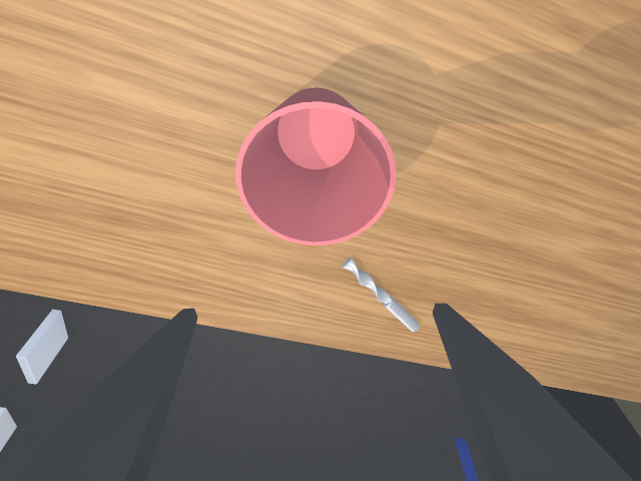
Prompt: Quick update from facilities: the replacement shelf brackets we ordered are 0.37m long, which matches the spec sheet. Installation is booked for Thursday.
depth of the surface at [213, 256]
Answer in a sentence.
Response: It's roughly 0.316m from the lens.

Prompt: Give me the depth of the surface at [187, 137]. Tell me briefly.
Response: Roughly 0.244m.

